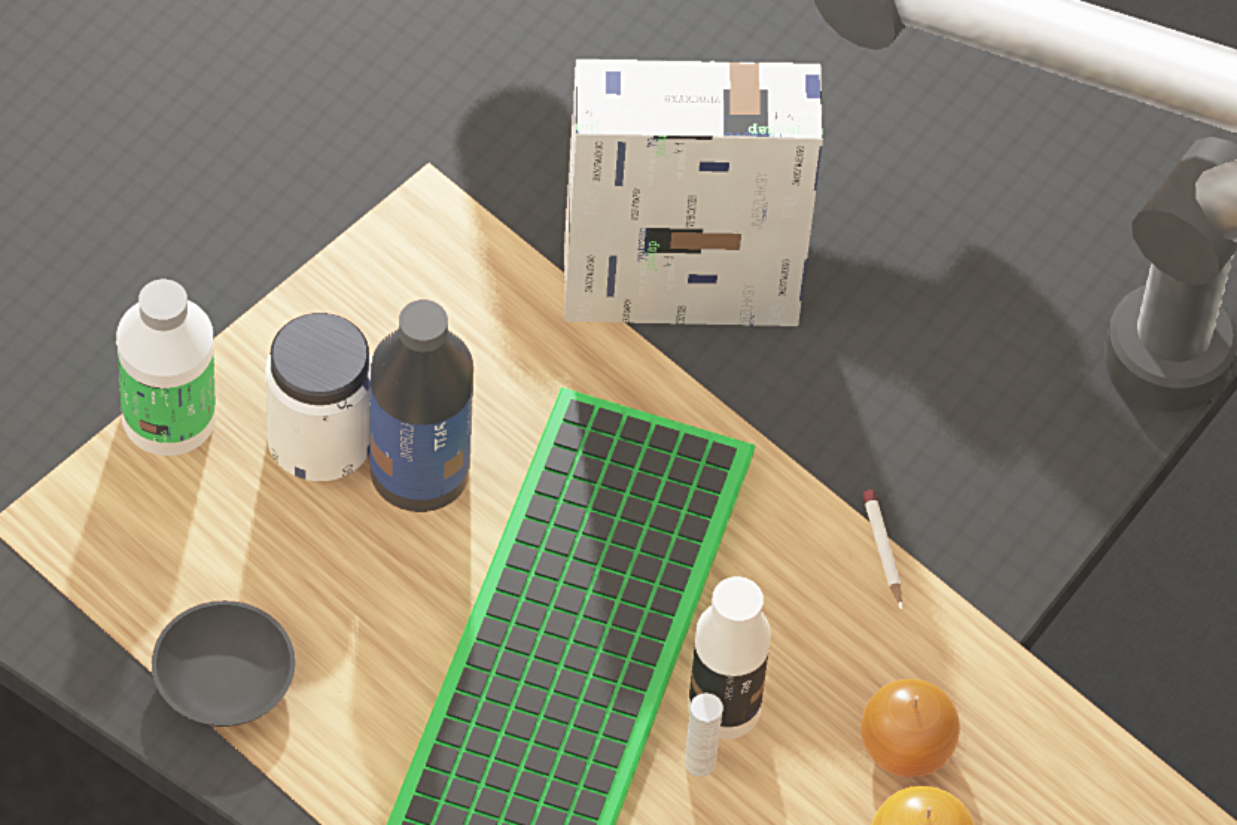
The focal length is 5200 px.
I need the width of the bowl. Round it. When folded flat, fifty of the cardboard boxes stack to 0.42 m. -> 0.1 m
